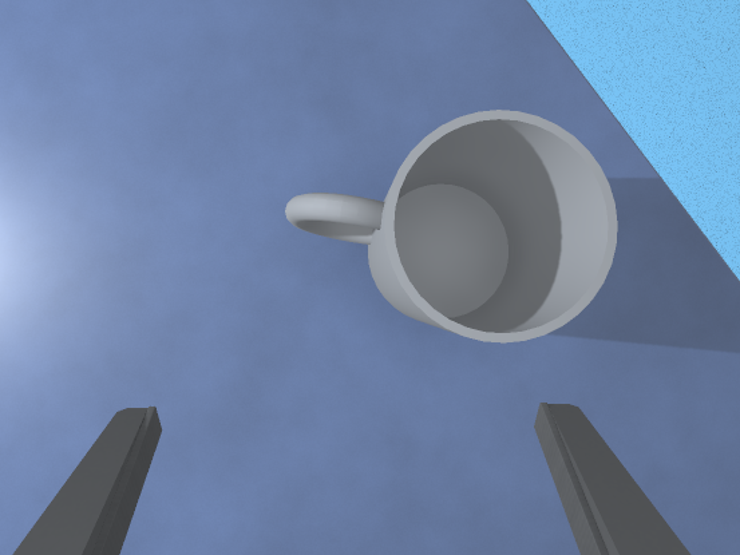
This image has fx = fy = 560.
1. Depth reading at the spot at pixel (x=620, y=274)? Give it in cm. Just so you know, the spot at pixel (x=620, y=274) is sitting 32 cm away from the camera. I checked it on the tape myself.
32 cm
